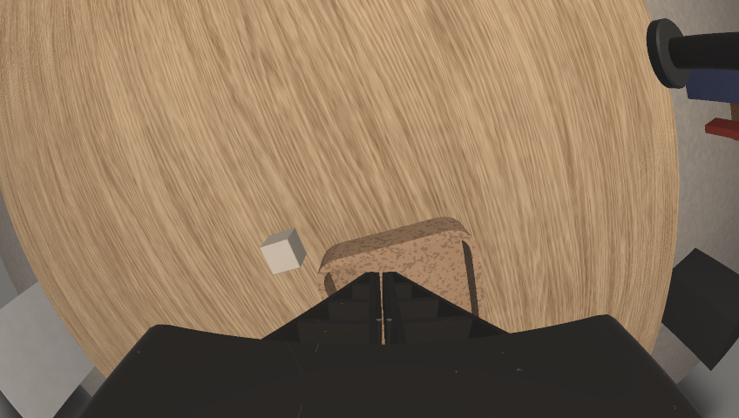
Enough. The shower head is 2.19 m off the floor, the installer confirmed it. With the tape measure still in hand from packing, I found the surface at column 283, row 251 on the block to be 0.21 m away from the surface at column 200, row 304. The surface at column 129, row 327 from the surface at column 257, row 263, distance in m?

0.385 m

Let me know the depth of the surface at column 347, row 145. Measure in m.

0.316 m

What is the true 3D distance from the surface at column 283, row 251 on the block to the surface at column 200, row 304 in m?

0.21 m

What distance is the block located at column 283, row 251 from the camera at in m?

0.315 m

